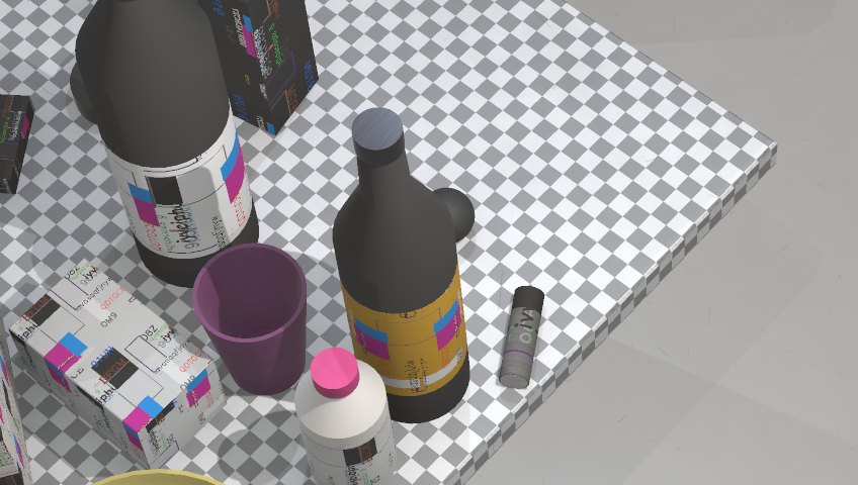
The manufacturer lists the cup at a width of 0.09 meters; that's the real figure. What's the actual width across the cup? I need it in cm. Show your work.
True size ≈ 9.0 cm, as given
No estimate is needed, so the answer is 9.0 cm.
